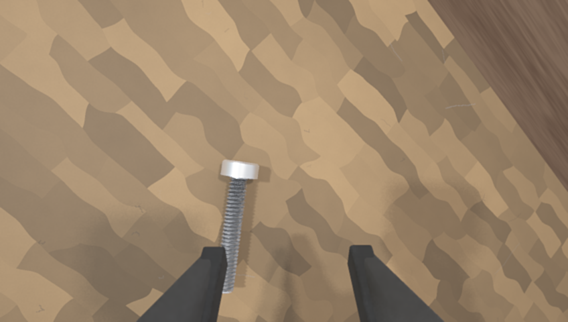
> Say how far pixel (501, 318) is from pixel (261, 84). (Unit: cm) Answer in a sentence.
I get 28.8 cm.
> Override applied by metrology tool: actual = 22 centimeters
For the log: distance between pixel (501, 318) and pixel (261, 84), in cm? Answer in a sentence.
I'll go with the given 22 cm.
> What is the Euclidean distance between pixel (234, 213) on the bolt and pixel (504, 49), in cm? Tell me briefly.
Straight line: 41.5 cm.
